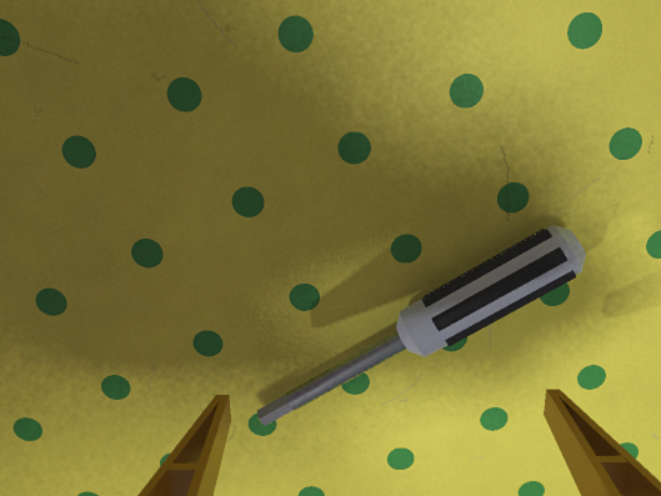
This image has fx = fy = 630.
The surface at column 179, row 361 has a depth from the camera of 180 millimetres.
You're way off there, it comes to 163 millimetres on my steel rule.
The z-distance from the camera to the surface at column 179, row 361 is 163 millimetres.
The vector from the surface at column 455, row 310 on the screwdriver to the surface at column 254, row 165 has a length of 57 millimetres.
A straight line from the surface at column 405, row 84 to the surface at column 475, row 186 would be 29 millimetres long.
